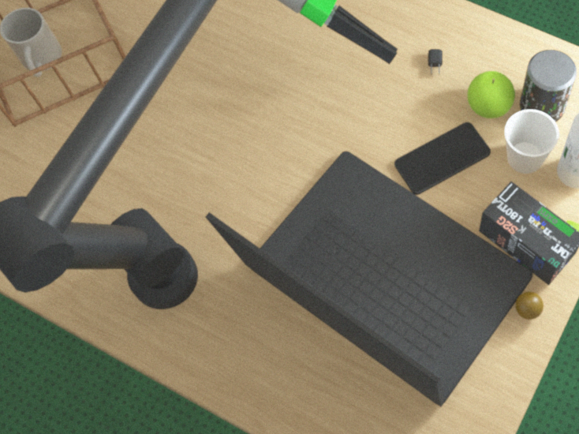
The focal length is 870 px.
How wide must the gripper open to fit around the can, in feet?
0.2
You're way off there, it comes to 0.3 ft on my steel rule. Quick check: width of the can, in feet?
0.3
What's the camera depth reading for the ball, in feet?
5.2
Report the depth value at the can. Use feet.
5.5
